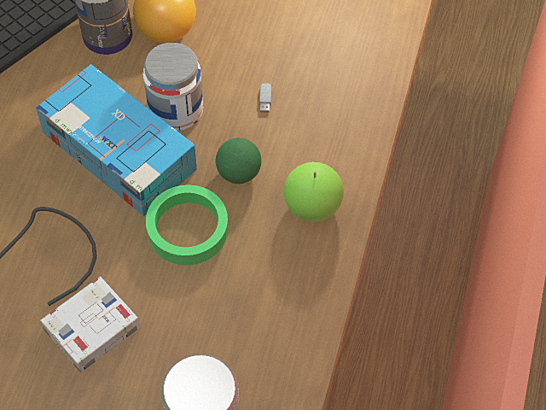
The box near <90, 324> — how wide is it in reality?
about 0.09 m
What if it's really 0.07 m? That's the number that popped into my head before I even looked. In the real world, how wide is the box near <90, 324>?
about 0.09 m
